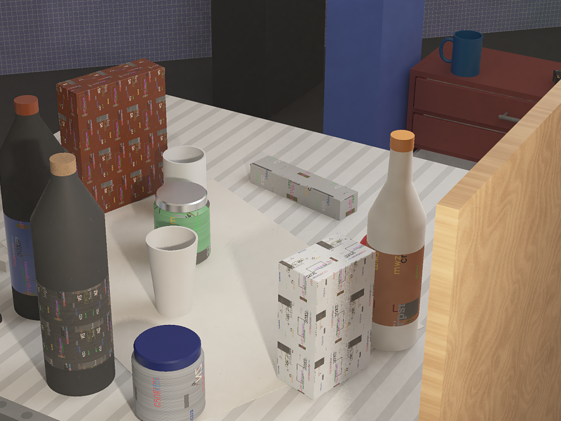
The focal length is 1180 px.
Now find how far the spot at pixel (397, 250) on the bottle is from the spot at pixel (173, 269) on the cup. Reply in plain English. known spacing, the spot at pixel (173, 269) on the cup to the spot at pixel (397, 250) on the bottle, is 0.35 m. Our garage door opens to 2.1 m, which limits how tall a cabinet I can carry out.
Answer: I'll go with the given 0.35 m.
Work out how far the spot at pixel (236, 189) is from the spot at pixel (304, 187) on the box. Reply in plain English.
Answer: Straight line: 0.15 m.
